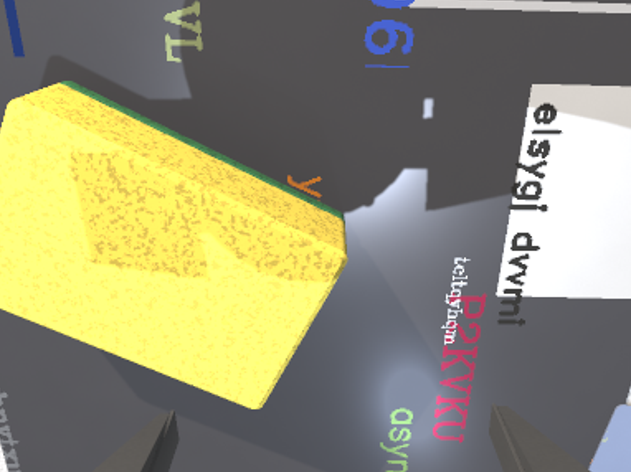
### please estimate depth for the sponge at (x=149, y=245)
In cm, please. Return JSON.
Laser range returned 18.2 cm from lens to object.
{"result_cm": 18.2}

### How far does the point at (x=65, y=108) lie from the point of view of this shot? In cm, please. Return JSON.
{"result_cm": 17.7}

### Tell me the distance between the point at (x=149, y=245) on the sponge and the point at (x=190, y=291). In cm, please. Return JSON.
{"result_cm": 2}

